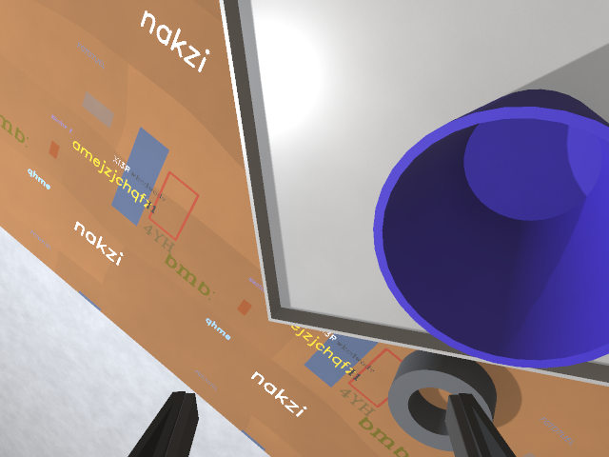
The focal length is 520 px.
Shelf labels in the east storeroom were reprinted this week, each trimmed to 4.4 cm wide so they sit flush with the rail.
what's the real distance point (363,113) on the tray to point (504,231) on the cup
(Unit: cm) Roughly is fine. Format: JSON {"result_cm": 8}
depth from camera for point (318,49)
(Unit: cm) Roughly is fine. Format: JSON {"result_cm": 23}
